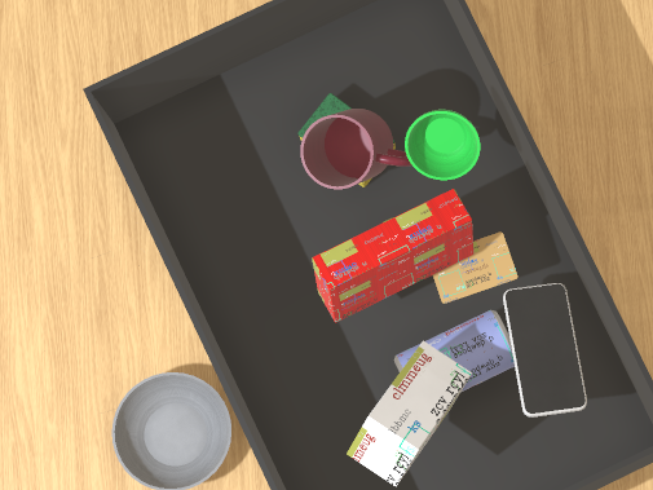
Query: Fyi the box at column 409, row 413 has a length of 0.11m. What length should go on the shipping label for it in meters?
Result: 0.11
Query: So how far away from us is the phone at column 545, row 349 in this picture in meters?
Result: 2.27
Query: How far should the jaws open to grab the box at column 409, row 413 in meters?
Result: 0.05
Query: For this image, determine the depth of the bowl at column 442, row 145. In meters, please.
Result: 2.27
